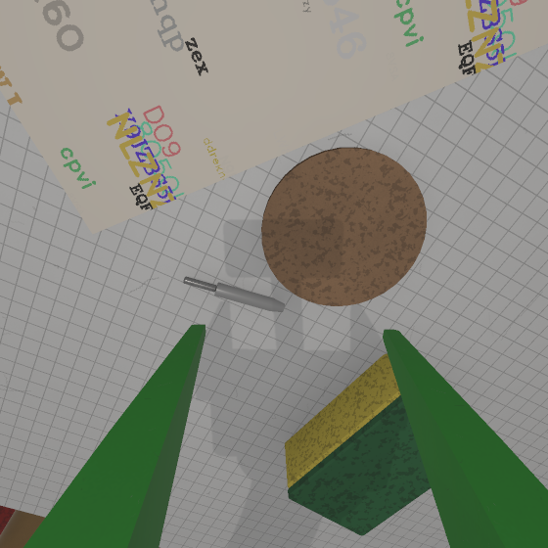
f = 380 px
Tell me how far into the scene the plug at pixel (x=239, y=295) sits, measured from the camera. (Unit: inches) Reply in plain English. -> Approximately 8.1 inches.
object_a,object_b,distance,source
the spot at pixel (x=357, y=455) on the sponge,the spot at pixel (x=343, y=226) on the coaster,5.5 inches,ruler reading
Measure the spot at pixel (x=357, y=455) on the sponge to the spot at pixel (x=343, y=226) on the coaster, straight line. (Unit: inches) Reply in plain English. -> It's 5.5 inches, as stated.
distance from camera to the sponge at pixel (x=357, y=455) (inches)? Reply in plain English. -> That's 9.1 inches.
